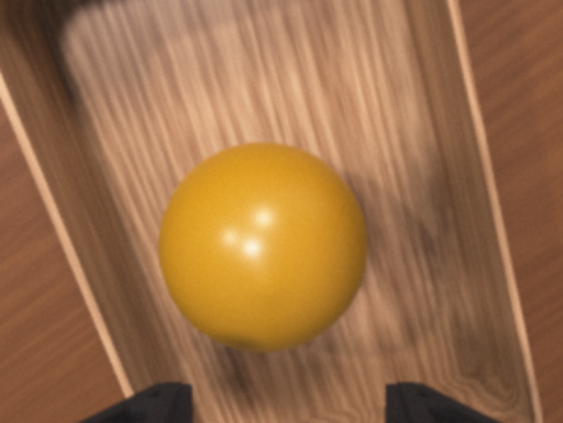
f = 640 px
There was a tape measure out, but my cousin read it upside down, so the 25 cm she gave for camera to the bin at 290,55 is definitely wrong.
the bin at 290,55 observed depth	22.1 cm.
